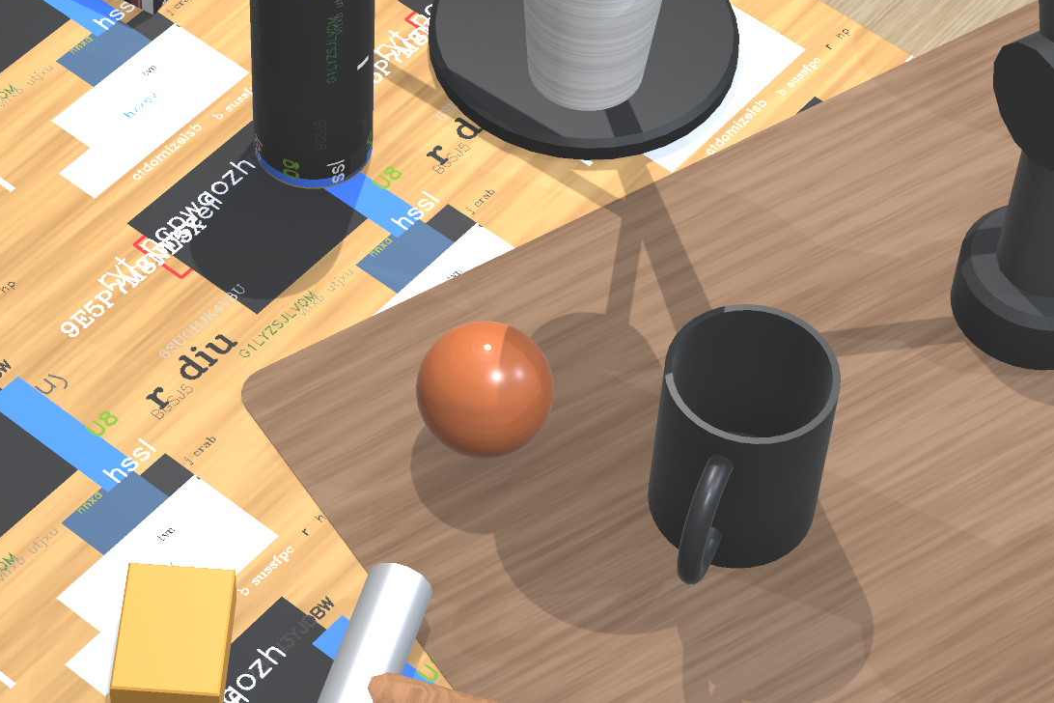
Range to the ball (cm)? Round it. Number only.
129
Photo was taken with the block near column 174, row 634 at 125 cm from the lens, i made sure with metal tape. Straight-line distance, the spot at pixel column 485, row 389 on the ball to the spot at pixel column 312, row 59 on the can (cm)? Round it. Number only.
17
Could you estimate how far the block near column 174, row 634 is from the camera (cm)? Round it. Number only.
125
